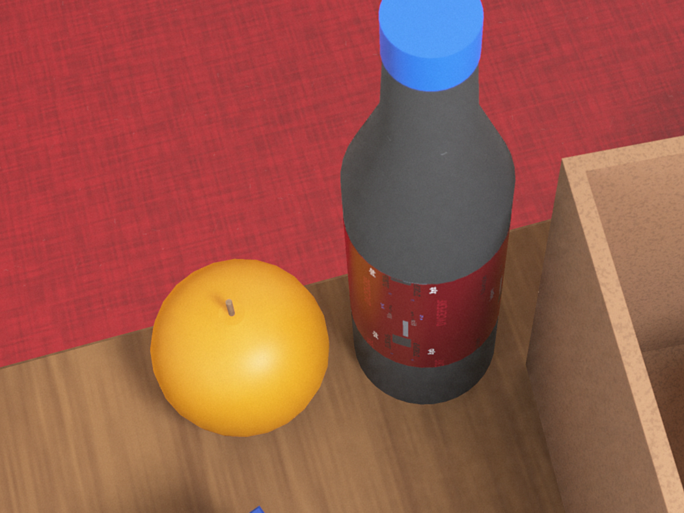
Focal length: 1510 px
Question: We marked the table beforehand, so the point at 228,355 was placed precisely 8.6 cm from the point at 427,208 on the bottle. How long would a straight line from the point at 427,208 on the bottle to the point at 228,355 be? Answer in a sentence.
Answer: The answer is 8.6 cm.

